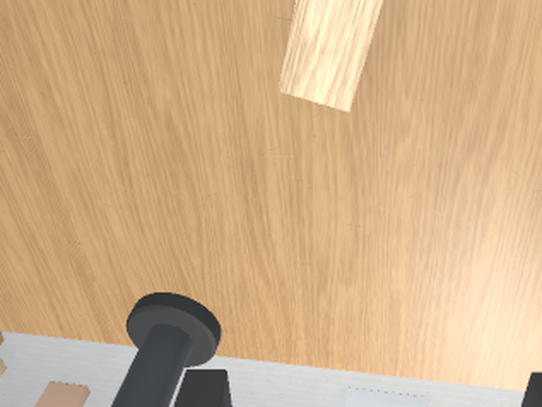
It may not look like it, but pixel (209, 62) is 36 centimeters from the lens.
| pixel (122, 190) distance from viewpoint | 44 centimeters. |
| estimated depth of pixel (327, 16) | 29 centimeters. |
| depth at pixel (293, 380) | 194 centimeters. |
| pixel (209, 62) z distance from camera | 36 centimeters. |
